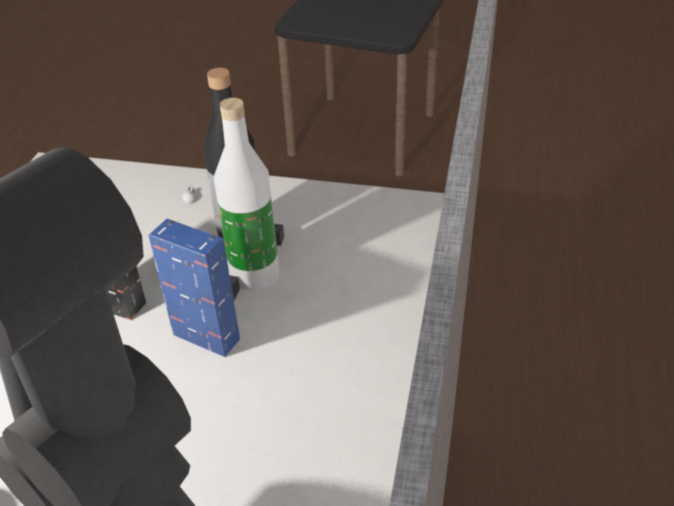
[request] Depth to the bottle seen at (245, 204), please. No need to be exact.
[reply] About 110 cm.
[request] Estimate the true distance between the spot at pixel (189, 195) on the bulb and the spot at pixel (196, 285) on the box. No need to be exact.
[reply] ~36 cm
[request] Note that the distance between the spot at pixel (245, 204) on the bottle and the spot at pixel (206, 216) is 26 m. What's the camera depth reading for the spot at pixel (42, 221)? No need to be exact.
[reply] The spot at pixel (42, 221) sits about 50 cm away.
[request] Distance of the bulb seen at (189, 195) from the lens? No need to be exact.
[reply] Its depth is about 136 cm.
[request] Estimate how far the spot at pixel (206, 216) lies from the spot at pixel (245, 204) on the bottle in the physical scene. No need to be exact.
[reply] About 26 cm, going by the photo. Is 26 m a typo?
